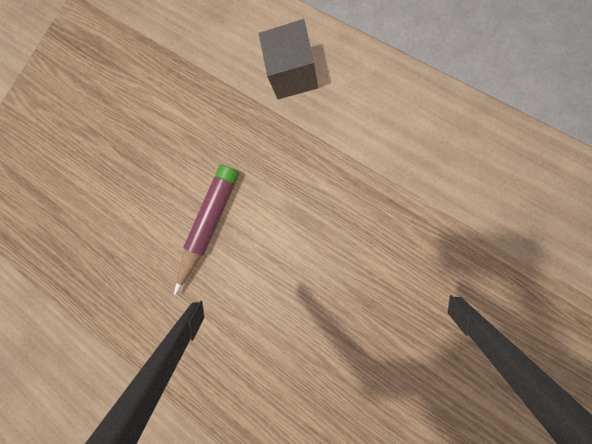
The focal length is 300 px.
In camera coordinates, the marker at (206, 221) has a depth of 232 millimetres.
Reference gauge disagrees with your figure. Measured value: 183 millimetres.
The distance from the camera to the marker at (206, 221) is 183 millimetres.
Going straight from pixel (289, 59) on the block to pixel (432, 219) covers 123 millimetres.
